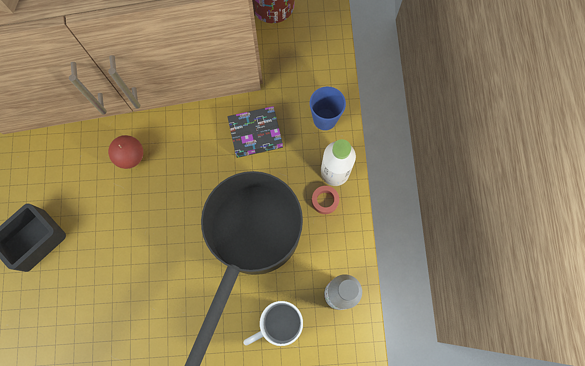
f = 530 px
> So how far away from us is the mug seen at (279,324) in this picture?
roughly 36.4 inches
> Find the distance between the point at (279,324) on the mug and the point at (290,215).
roughly 7.7 inches
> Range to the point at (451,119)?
roughly 53.8 inches
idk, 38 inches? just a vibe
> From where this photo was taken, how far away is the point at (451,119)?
roughly 53.8 inches
